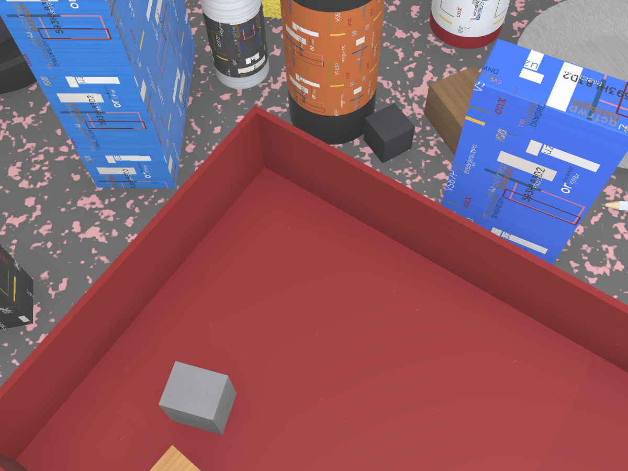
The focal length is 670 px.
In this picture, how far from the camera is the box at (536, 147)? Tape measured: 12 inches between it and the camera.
12 inches.

